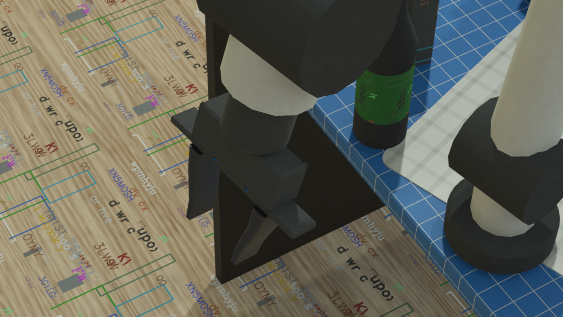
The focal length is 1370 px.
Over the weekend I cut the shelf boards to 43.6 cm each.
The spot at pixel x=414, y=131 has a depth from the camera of 151 cm.
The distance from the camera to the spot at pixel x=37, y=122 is 233.4 cm.
